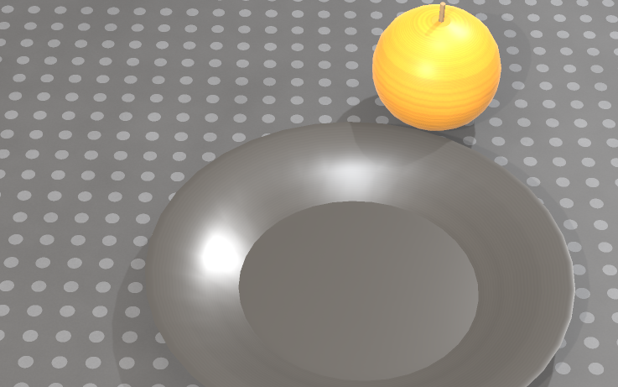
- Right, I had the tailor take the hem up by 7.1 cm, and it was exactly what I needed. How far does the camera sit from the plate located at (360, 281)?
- 66 cm
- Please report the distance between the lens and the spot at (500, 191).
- 68.7 cm
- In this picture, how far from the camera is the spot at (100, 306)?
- 65.2 cm
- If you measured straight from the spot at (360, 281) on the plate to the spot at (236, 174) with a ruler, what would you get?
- 8.1 cm
